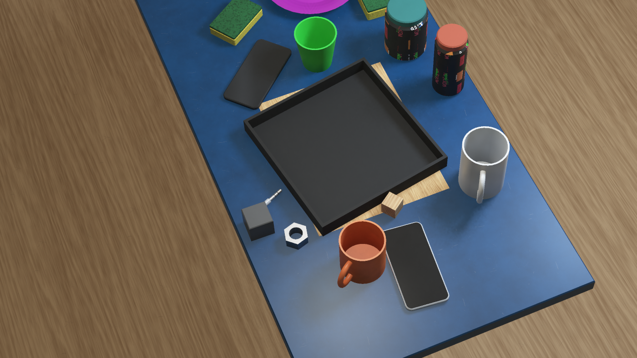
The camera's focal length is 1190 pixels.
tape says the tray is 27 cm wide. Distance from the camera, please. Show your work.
Physical size = 27.0 cm (your figure)
Edges: (281, 179), (406, 108)
Size in pixels = √((406 - 281)² + (179 - 108)²) = 144 px
Depth = focal length · physical size / size in pixels = 1190 · 27.0 / 144 = 223.1 cm
